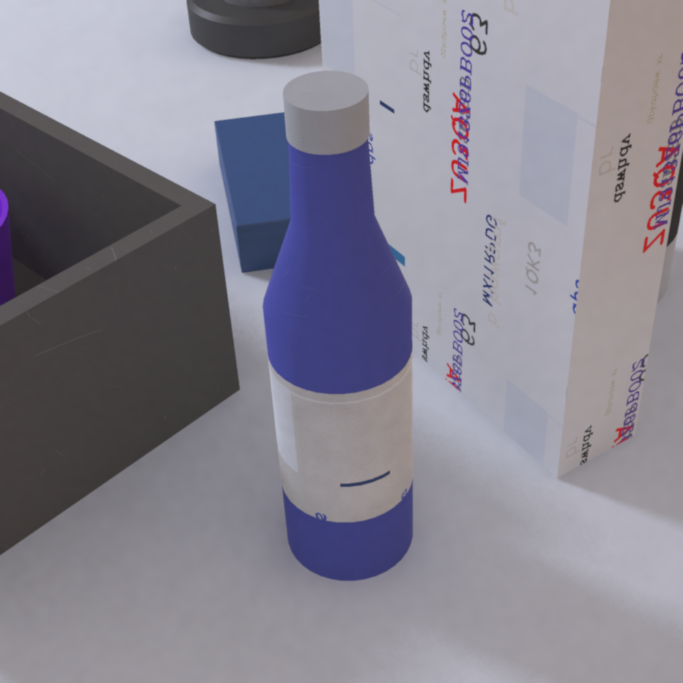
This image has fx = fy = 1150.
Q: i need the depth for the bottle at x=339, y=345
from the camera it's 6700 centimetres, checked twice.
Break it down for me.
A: 6700 centimetres can't be right, so I'll go by the picture.
Physical size ≈ 5.8 cm
Endpoints: (266, 333), (412, 318)
Size in the image = √((412 − 266)² + (333 − 318)²) = 147 px
Distance from the camera = focal length × physical size ÷ size in the image = 1150 × 5.8 ÷ 147 = 45.4 cm
